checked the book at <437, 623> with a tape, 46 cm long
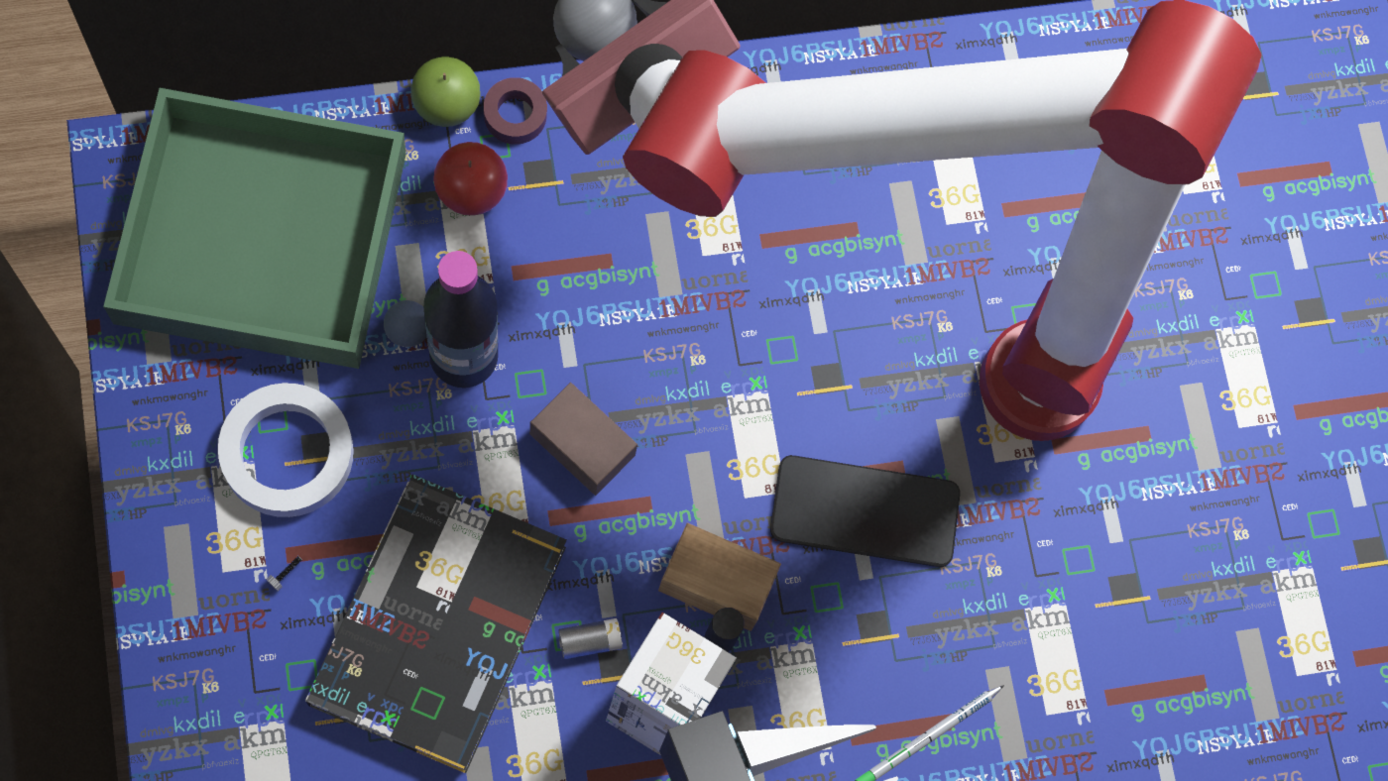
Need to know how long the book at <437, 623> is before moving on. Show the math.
True span ≈ 46.0 cm, as given
Answer: 46.0 cm
